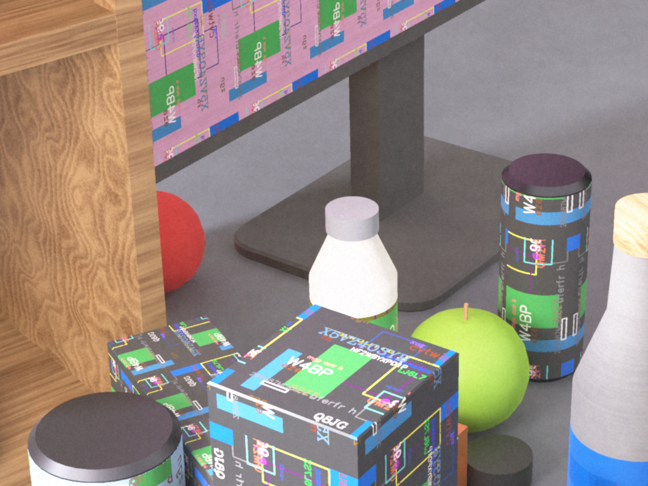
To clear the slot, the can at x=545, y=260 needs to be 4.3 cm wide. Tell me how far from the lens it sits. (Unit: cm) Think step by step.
True size ≈ 5.2 cm
Edges: (499, 266), (586, 269)
Apparent size = √((586 − 499)² + (269 − 266)²) = 87 px
Focal length ≈ 1780 px
Distance from the camera = focal length × true size ÷ apparent size = 1780 × 5.2 ÷ 87 = 106.4 cm
